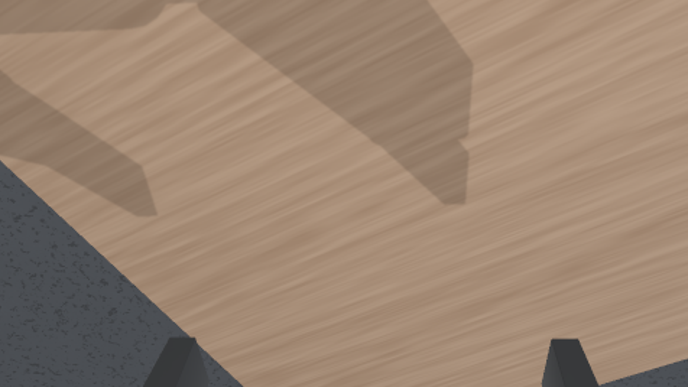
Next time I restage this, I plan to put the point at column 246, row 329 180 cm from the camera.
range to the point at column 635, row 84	11.7 cm
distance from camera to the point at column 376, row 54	11.7 cm
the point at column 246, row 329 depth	17.1 cm
